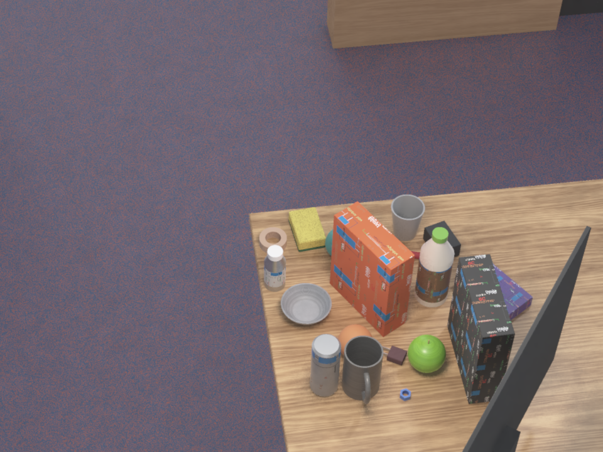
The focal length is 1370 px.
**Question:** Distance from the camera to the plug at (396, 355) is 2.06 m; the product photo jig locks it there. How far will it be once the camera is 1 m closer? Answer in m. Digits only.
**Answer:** 1.06

